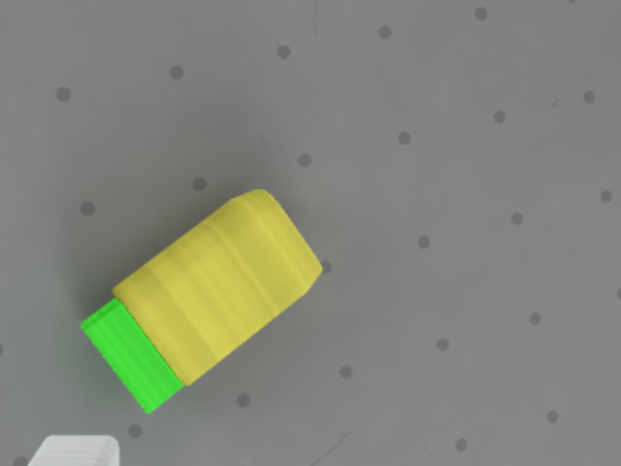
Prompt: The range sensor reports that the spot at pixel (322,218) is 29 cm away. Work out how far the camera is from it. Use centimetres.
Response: 29 cm

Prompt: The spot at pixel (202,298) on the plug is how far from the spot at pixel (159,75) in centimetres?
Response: 5.4 cm

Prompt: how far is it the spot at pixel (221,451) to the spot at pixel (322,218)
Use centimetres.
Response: 6.1 cm

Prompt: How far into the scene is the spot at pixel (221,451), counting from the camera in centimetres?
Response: 28.7 cm

